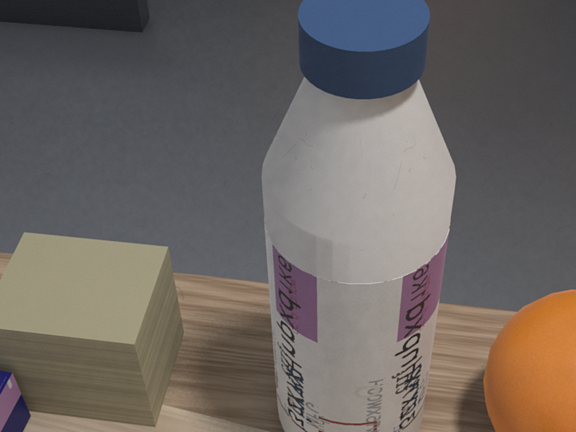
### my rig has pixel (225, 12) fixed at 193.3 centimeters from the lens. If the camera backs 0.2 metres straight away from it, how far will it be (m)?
Going by the figure you gave, it's 2.133 metres.

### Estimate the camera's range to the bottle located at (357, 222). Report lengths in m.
That's 0.219 metres.

